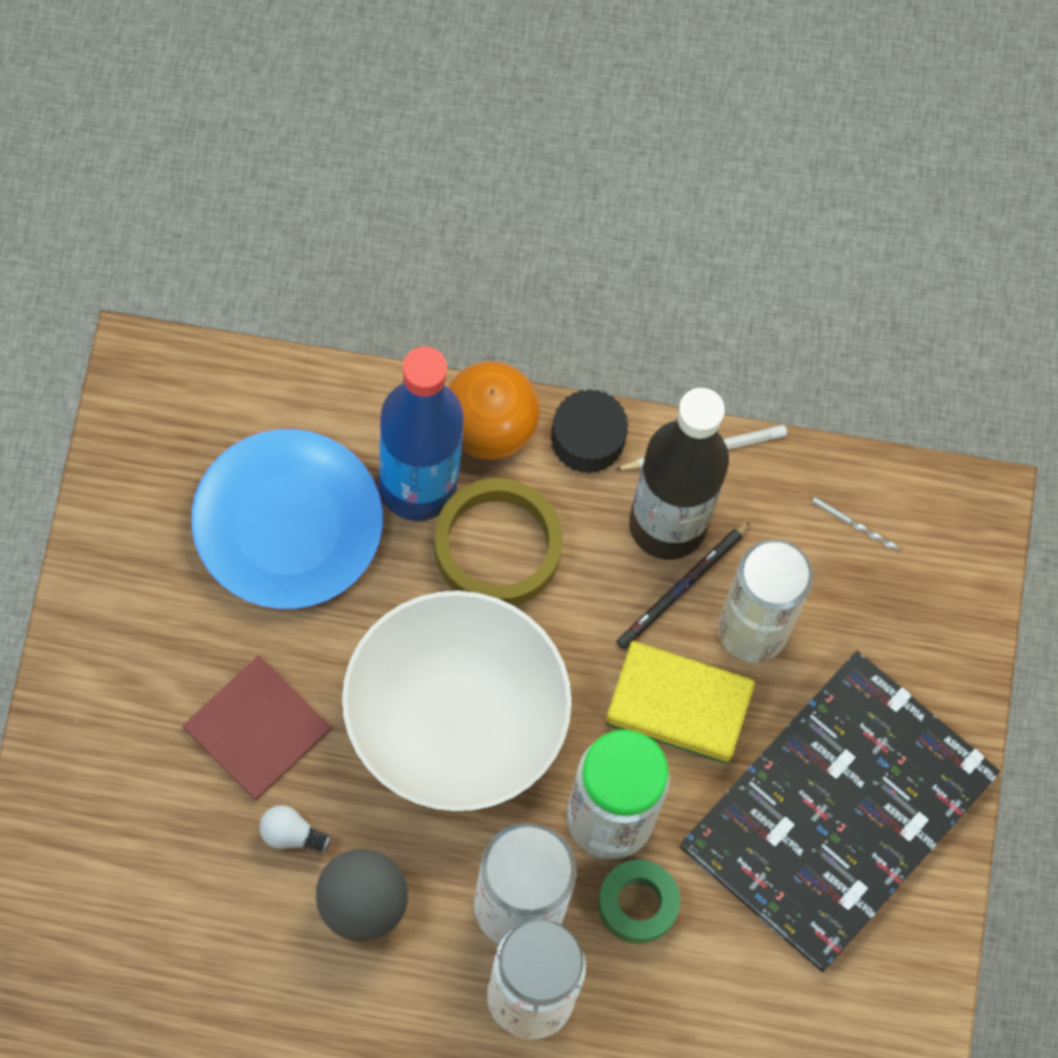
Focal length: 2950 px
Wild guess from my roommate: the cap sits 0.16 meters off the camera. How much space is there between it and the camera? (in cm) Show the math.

Actual size ≈ 5.6 cm
Edges: (552, 425), (625, 437)
Size in pixels = √((625 − 552)² + (437 − 425)²) = 74 px
Depth = focal length × actual size / size in pixels = 2950 × 5.6 / 74 = 223.2 cm
